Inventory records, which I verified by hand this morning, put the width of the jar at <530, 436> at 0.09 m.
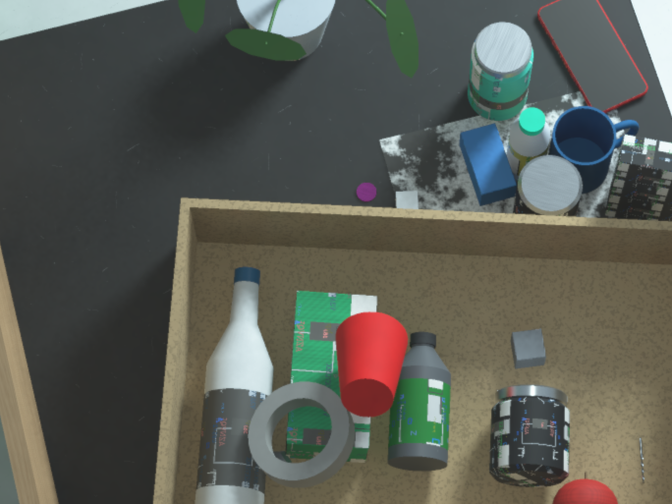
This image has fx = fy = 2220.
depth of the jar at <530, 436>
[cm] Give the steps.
True size = 9.0 cm (your figure)
Edges: (490, 435), (569, 435)
Size in the image = 569 - 490 = 79 px
Depth = focal length · true size / size in the image = 2220 · 9.0 / 79 = 252.9 cm
